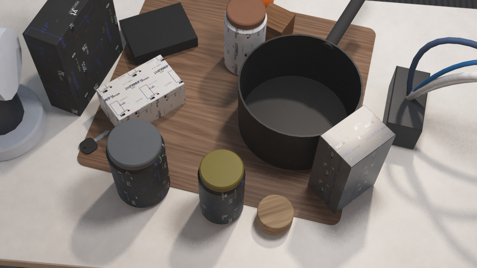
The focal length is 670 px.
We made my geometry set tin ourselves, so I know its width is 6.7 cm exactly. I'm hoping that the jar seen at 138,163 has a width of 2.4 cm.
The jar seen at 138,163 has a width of 8.3 cm.
